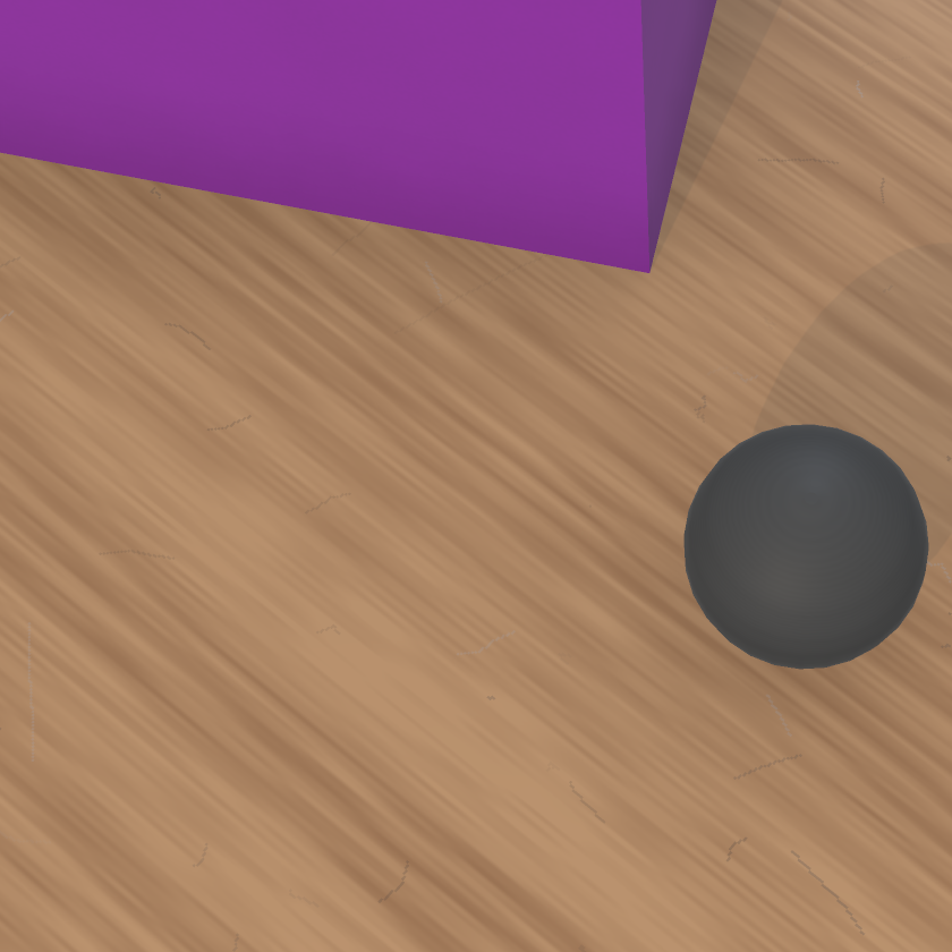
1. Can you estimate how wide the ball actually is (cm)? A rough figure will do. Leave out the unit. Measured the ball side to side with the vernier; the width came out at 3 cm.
3
